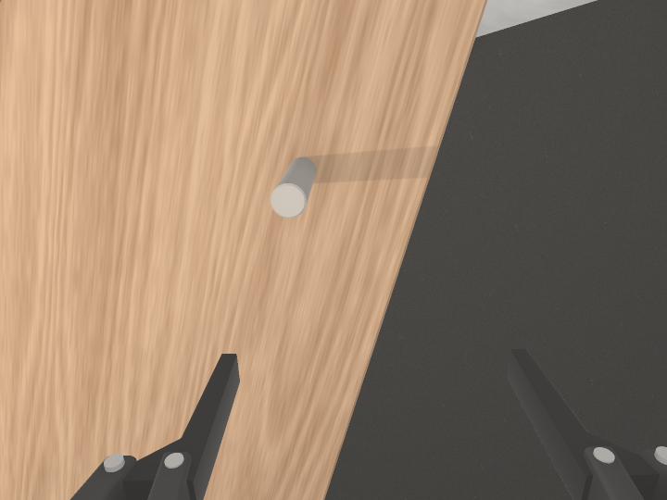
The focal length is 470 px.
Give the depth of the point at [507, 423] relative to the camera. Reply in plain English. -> I'd estimate 1340 millimetres.
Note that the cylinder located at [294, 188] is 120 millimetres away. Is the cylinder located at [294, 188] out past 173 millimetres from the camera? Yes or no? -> No.
